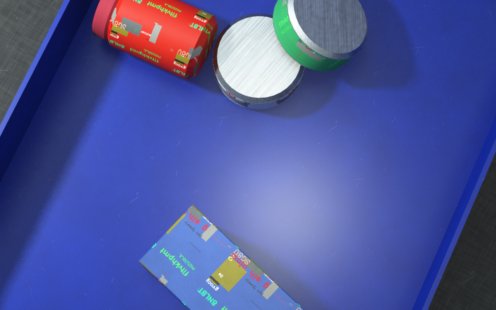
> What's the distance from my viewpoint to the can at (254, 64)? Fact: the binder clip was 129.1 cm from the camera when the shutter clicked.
around 107.2 cm
